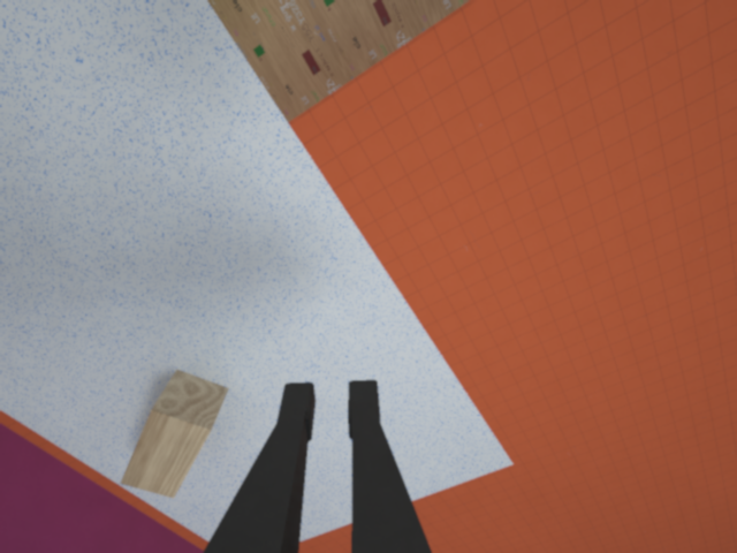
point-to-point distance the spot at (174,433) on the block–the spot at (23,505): 57.5 centimetres.
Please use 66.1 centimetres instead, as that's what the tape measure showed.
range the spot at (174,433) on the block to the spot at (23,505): 66.1 centimetres.
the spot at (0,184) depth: 27.1 centimetres.
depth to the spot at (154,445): 33.6 centimetres.
